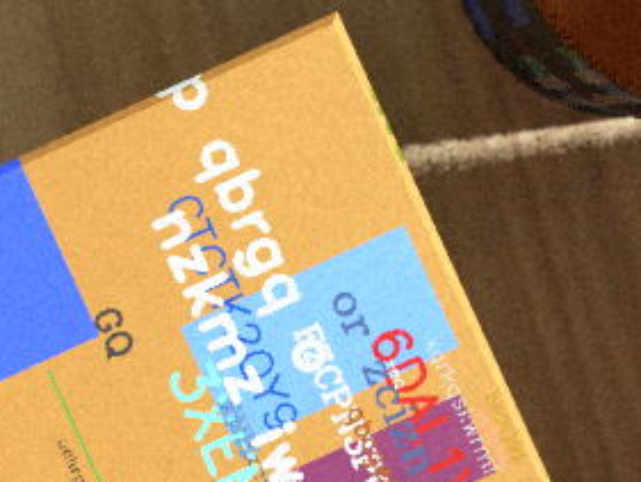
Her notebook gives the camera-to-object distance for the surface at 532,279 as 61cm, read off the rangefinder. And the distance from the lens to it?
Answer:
It's 61cm away.
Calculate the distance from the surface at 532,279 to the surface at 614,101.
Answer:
Straight line: 11.2cm.
